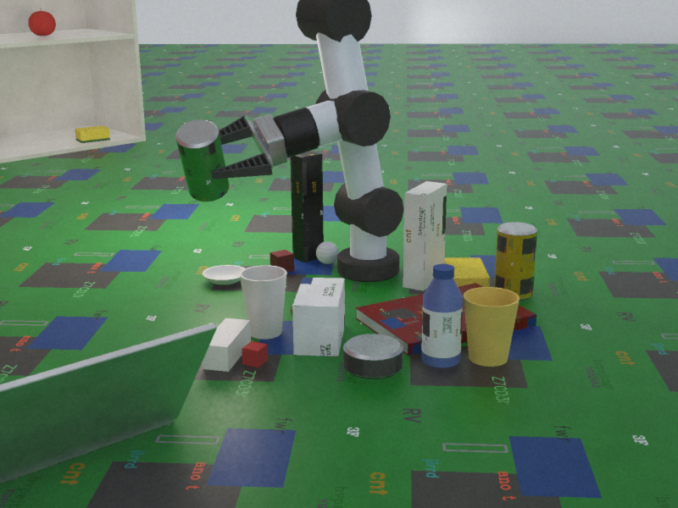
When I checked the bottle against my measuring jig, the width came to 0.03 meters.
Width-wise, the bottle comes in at 0.03 meters.
